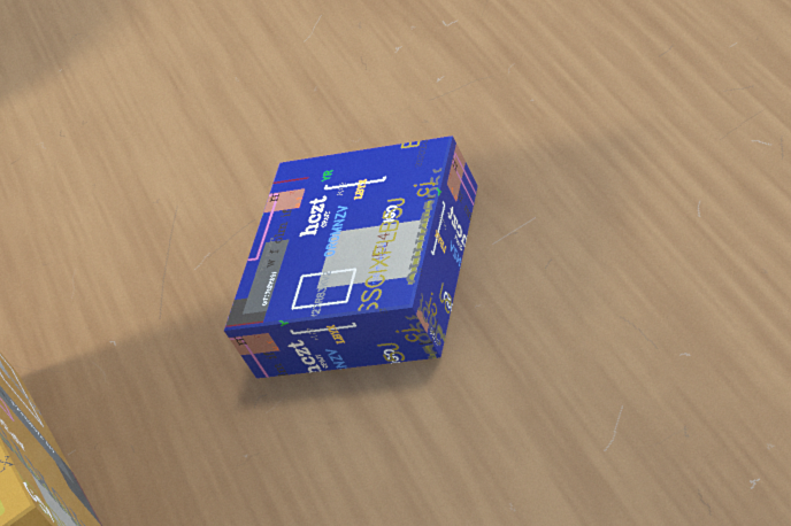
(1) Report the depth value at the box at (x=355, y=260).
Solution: Approximately 58.5 centimetres.
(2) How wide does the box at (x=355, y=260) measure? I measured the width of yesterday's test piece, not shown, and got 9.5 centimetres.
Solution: It measures about 7.6 centimetres.
